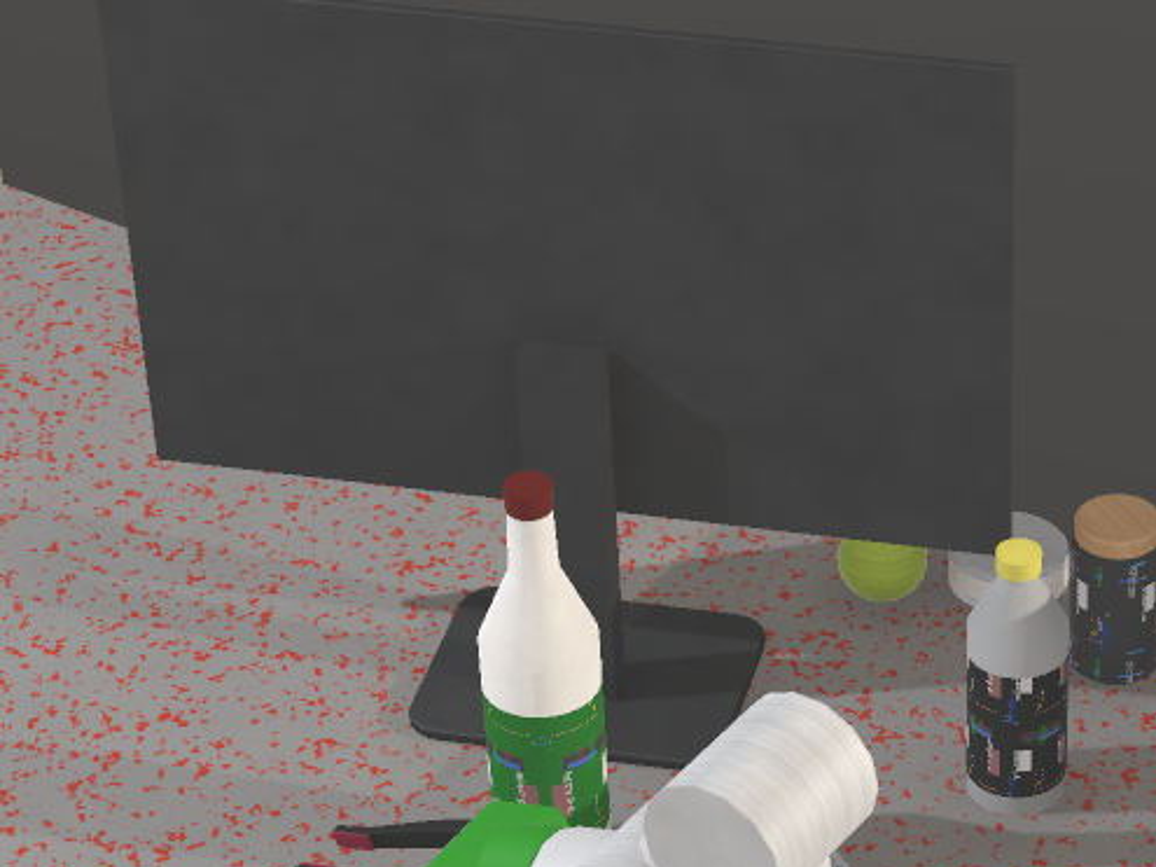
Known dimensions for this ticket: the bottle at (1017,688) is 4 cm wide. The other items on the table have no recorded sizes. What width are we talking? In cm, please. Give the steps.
Physical size ≈ 4.0 cm (given)
Answer: 4.0 cm
